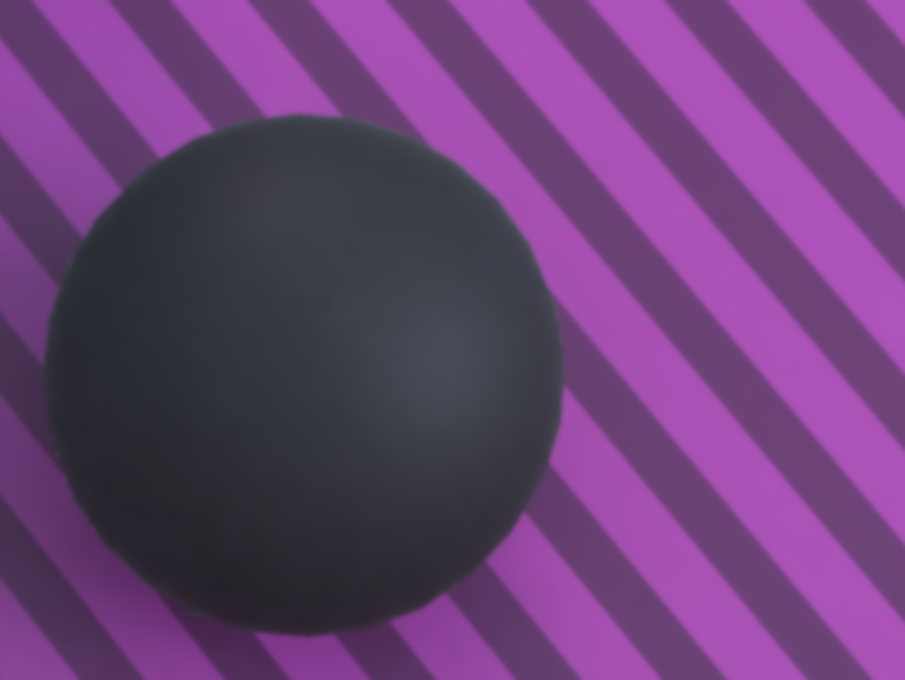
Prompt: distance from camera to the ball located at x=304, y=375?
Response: 0.197 m.

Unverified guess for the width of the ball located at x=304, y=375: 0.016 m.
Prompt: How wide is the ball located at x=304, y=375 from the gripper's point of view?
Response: 0.041 m.

